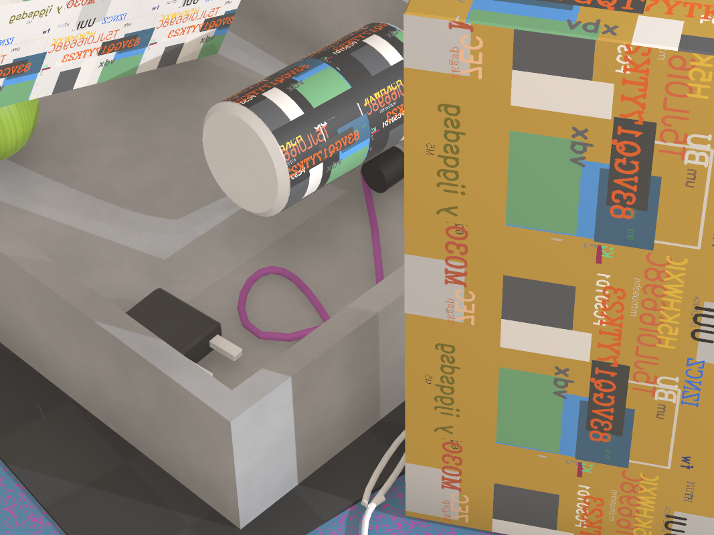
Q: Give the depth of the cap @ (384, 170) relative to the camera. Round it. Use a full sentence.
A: In camera coordinates, the cap @ (384, 170) has a depth of 107 centimetres.
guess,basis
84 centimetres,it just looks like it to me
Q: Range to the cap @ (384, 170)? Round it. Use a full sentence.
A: The cap @ (384, 170) is at a depth of 107 centimetres.
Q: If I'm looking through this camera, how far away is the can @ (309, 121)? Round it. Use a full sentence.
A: The distance from the camera to the can @ (309, 121) is 101 centimetres.
